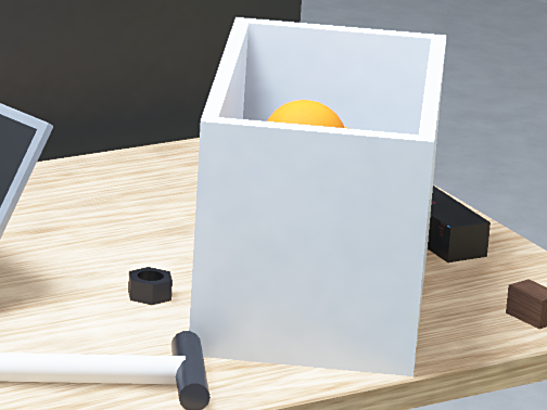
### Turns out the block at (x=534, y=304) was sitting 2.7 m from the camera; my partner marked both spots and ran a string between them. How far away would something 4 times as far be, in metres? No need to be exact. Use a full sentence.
Going by the figure you gave, it's 10.8 m.

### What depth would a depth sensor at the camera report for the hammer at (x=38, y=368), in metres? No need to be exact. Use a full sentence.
The range from the camera to the hammer at (x=38, y=368) is 2.5 m.

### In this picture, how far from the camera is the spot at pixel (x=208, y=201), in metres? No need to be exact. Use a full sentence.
The camera sees the spot at pixel (x=208, y=201) at a depth of 2.5 m.

